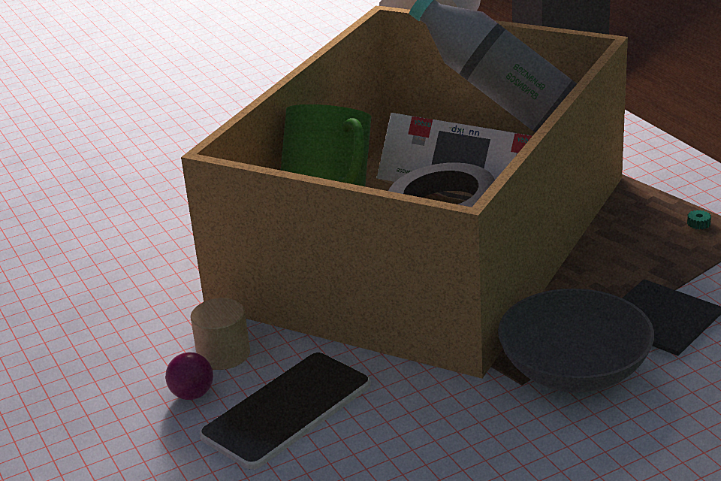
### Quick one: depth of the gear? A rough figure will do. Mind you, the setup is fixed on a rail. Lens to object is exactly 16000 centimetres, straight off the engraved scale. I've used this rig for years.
16000 centimetres can't be right. It looks like about 136 centimetres.

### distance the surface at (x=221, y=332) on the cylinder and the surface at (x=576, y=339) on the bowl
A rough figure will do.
33 centimetres.

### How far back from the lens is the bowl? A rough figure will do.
120 centimetres.

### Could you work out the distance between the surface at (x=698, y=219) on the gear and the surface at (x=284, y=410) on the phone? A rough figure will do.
50 centimetres.

